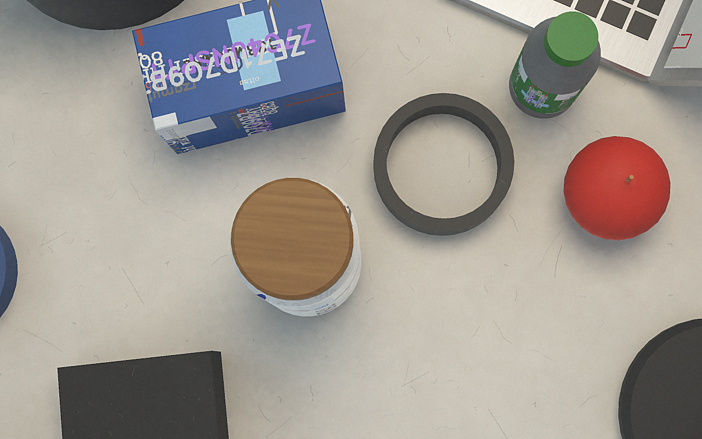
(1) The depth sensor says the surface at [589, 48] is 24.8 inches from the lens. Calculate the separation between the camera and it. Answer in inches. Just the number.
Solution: 24.8
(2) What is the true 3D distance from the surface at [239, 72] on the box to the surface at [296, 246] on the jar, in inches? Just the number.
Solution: 5.5
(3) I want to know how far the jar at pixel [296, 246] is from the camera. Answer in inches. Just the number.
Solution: 23
